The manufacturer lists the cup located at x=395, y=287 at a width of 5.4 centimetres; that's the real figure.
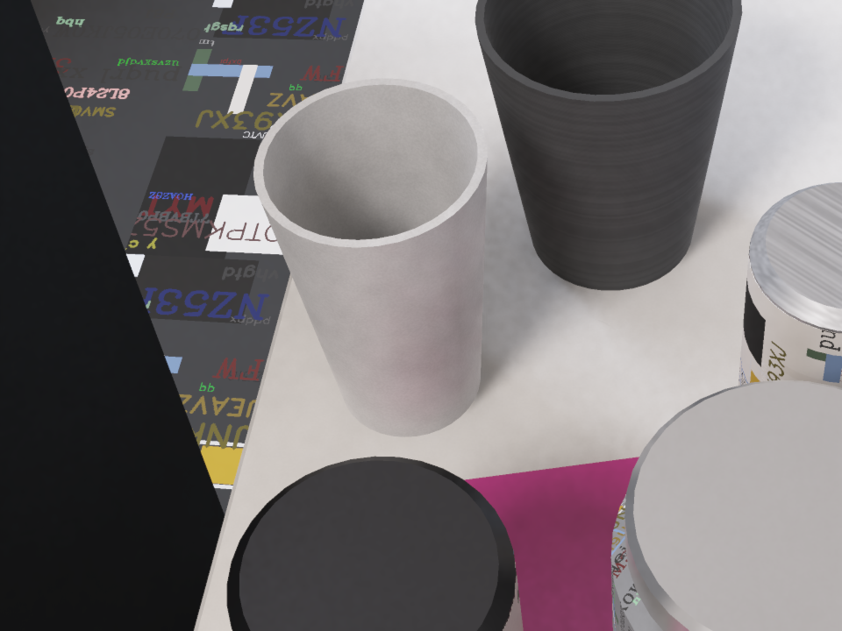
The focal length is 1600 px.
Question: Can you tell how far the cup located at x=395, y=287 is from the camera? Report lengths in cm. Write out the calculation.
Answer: Physical span = 5.4 cm (given)
Endpoints: (282, 254), (483, 260)
Span in pixels = sqrt((483 - 282)**2 + (260 - 254)**2) = 201 px
Depth = focal length * physical span / span in pixels = 1600 * 5.4 / 201 = 43.0 cm
